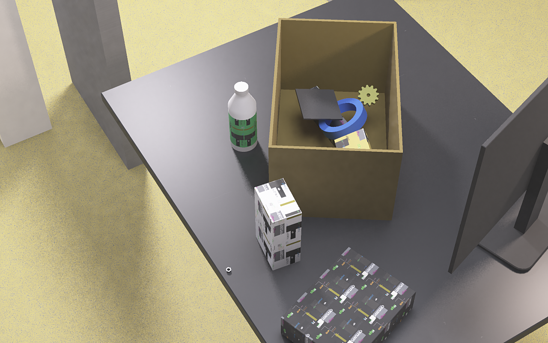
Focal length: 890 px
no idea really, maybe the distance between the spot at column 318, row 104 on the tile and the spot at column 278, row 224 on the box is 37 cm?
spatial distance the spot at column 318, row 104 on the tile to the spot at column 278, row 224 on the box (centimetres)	39
